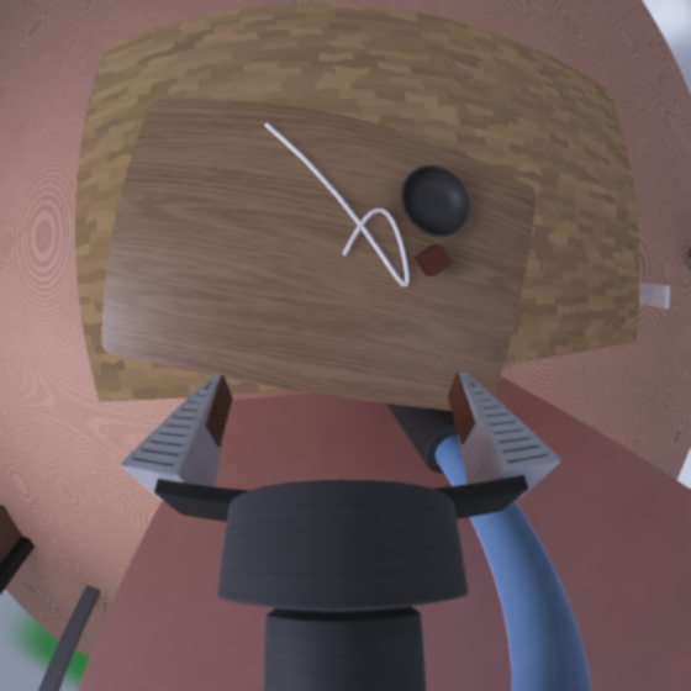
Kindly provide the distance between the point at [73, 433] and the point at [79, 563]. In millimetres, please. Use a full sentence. As the crow flies, the point at [73, 433] to the point at [79, 563] is 1238 millimeters.
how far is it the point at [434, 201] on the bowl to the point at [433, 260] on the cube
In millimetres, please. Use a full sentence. The segment joining the point at [434, 201] on the bowl and the point at [433, 260] on the cube has a length of 89 millimeters.
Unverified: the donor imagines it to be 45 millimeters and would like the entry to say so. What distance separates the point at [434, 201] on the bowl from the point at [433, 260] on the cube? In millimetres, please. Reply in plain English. Straight-line distance, the point at [434, 201] on the bowl to the point at [433, 260] on the cube: 89 millimeters.
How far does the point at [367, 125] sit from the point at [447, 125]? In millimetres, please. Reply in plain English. Straight-line distance, the point at [447, 125] to the point at [367, 125]: 121 millimeters.
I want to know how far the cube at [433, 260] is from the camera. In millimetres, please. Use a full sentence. The camera sees the cube at [433, 260] at a depth of 361 millimeters.
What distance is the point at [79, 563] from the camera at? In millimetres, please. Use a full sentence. The range from the camera to the point at [79, 563] is 1169 millimeters.
